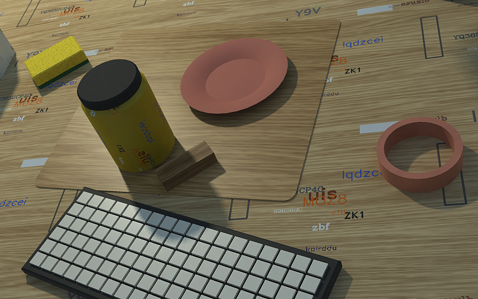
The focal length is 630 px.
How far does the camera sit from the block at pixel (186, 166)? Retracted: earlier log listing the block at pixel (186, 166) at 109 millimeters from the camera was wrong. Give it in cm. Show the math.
Real size ≈ 3.3 cm
Opposite edges: (180, 154), (192, 176)
Size in pixels = √((192 - 180)² + (176 - 154)²) = 25 px
Distance = focal length · real size / size in pixels = 630 · 3.3 / 25 = 83.2 cm
